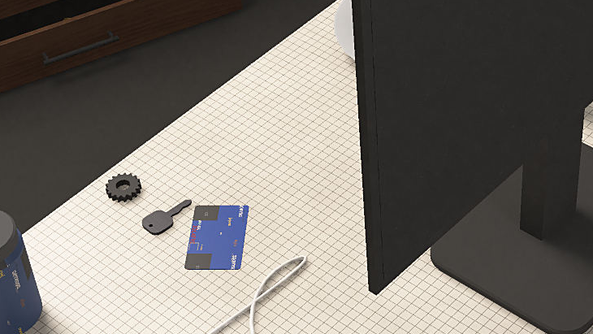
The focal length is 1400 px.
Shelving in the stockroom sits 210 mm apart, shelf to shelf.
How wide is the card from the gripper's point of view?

Maybe 53 mm.

